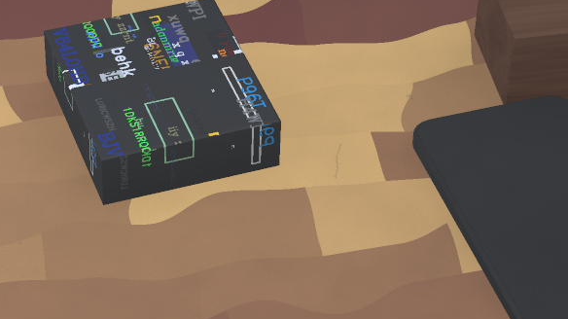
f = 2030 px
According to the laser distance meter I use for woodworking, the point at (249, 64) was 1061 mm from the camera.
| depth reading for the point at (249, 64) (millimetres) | 1061 |
